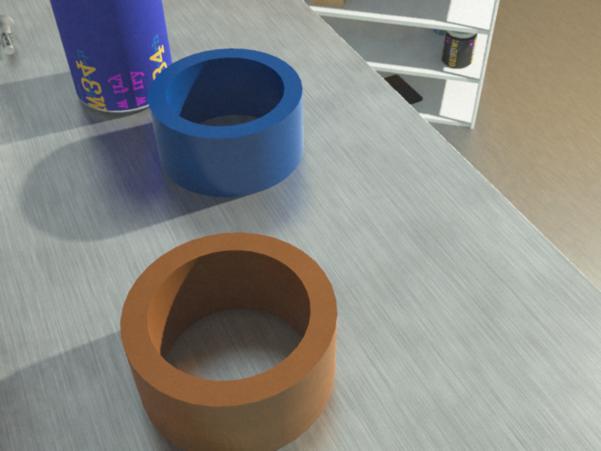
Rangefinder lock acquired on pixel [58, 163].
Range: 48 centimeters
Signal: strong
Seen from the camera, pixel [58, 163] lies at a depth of 48 centimeters.
